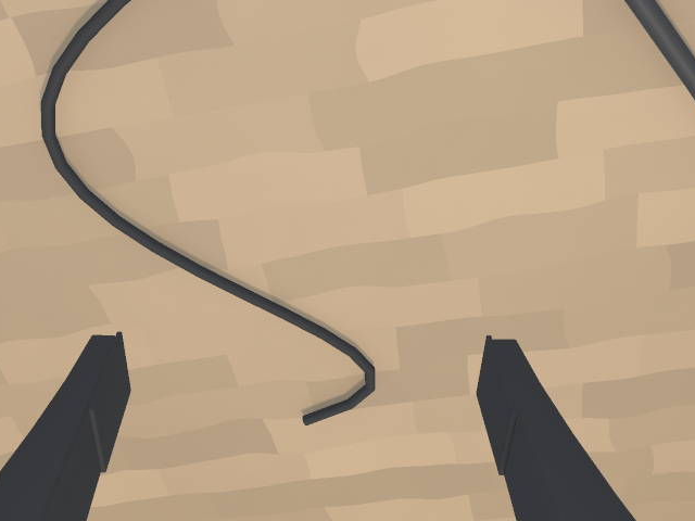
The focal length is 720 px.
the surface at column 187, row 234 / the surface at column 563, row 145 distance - 5.2 inches
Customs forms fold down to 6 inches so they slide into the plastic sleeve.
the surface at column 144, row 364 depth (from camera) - 11.4 inches
